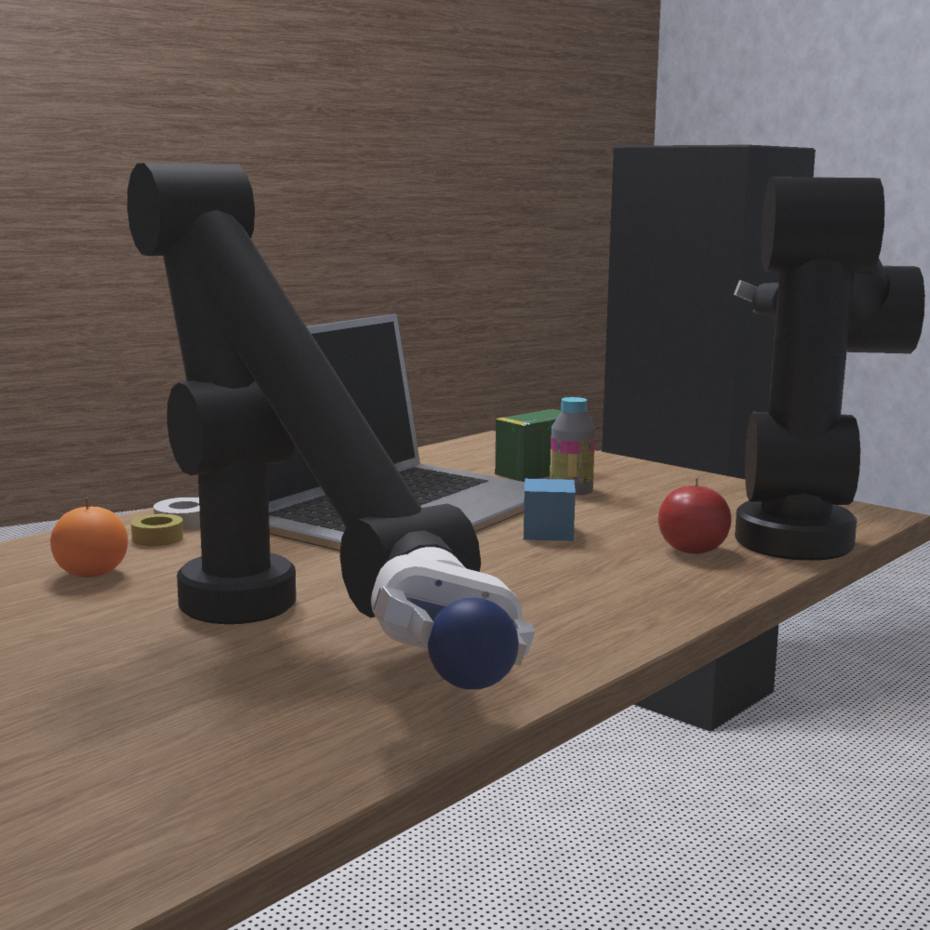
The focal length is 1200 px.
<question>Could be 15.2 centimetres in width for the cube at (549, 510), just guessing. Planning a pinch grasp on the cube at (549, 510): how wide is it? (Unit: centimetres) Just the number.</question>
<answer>5.2</answer>
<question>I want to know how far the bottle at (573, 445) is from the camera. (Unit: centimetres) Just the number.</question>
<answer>140.3</answer>
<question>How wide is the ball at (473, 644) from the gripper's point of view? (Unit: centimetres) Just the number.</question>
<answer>5.5</answer>
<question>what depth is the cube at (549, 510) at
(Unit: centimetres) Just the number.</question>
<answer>123.4</answer>
